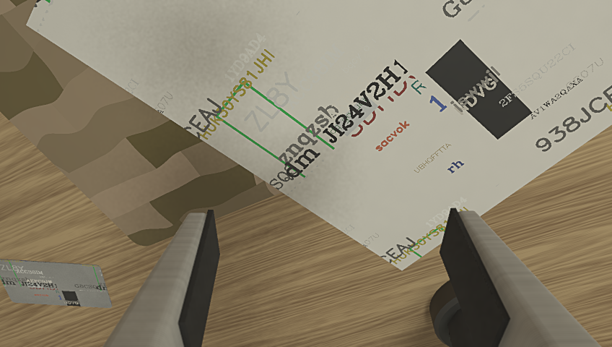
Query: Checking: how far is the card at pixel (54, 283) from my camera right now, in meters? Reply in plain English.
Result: Its depth is about 0.353 m.
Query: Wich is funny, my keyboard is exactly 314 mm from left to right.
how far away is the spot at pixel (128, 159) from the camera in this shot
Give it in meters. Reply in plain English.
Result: It's about 0.28 m away.
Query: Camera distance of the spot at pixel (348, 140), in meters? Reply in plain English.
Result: Roughly 0.269 m from the viewpoint.
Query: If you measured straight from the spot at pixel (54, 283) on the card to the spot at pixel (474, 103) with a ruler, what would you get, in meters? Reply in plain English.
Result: The distance is about 0.351 m.
